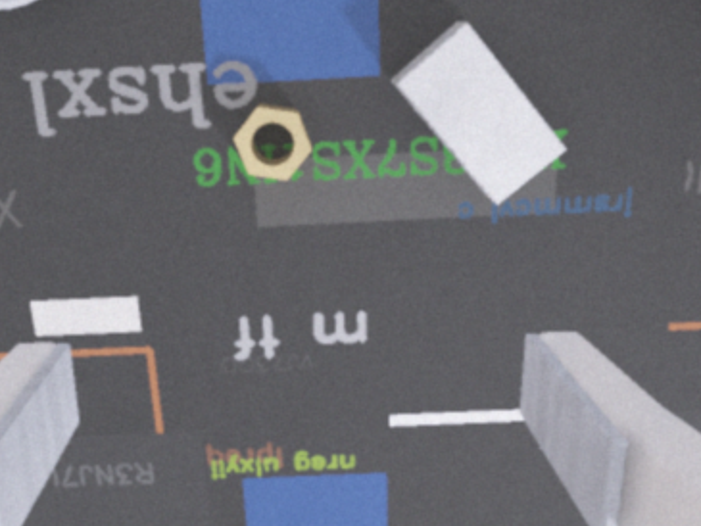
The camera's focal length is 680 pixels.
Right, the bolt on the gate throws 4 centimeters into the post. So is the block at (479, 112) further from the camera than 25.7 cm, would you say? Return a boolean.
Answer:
true
